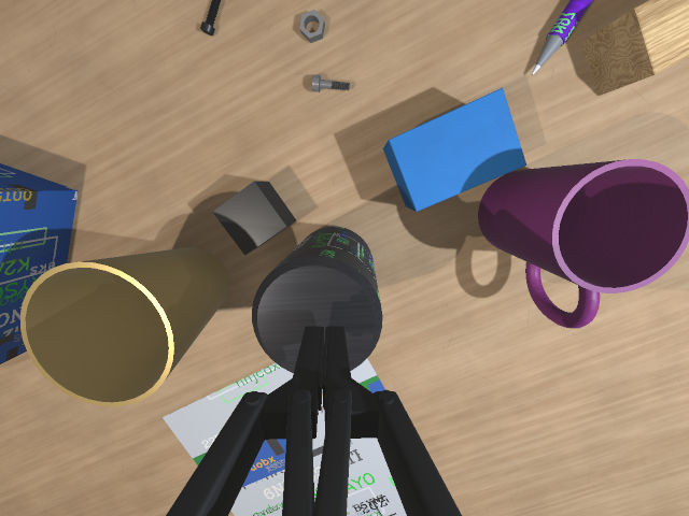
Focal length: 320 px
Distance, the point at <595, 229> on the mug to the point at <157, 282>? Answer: 28cm
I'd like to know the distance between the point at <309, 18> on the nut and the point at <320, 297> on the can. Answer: 21cm
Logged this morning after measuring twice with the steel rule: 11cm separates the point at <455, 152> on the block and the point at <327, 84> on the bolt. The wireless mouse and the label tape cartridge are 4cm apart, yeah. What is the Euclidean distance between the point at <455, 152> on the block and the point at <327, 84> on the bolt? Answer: 11cm
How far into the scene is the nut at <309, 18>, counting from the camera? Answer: 24cm
